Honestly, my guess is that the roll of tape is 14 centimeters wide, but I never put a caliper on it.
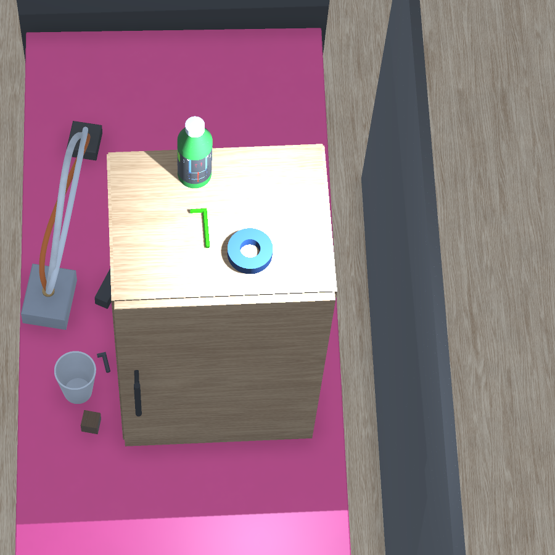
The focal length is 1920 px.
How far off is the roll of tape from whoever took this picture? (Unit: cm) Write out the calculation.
Physical size ≈ 6.9 cm
Opposite edges: (227, 251), (272, 251)
Size in pixels = 272 - 227 = 45 px
Depth = focal length · physical size / size in pixels = 1920 · 6.9 / 45 = 294.4 cm
